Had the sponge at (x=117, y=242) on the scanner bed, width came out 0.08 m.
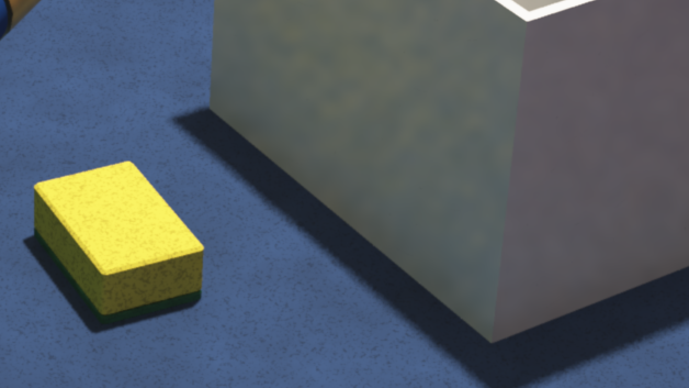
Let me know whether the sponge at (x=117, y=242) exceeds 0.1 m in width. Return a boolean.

False

